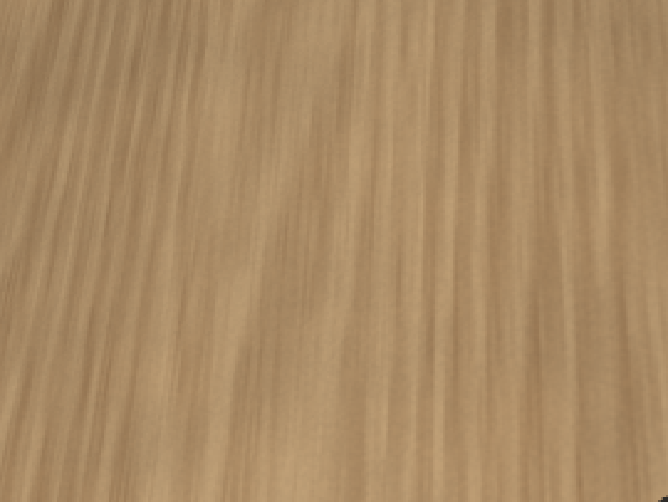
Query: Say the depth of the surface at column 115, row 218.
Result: 16.2cm
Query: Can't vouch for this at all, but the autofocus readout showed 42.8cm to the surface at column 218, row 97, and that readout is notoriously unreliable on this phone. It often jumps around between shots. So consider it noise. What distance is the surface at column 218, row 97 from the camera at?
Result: 16.6cm
